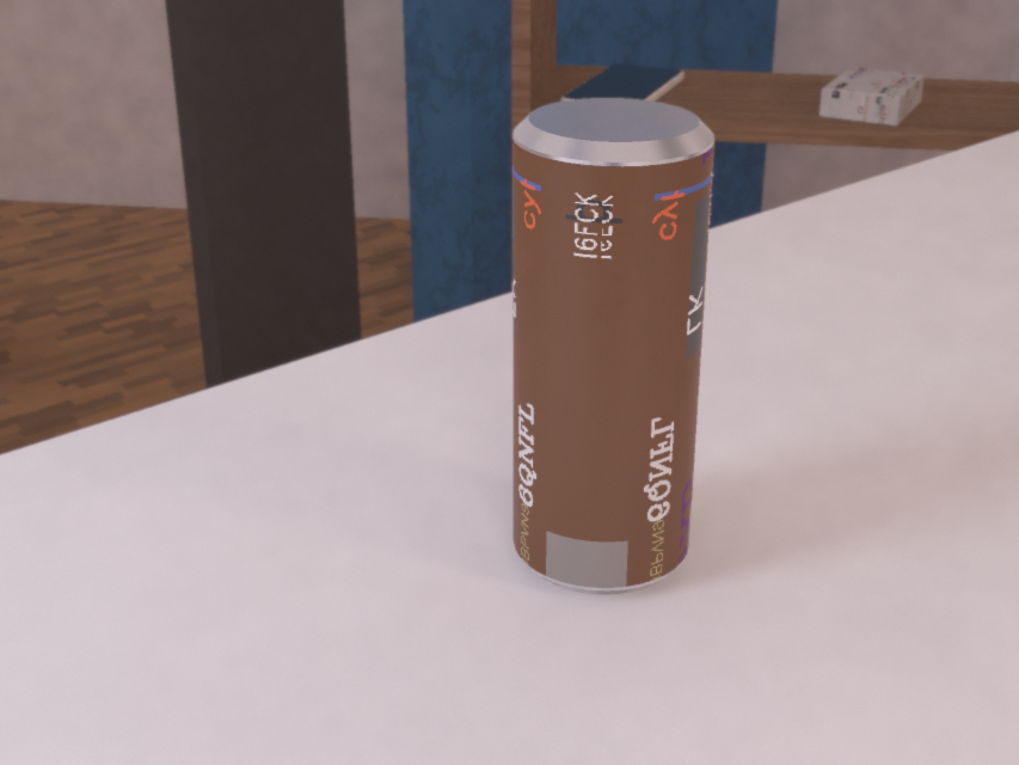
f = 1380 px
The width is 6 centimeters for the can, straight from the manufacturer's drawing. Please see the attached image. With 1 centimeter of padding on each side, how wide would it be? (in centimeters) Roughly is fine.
Going by the figure you gave, it's 8 centimeters.

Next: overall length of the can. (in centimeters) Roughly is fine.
It's 16 centimeters long.

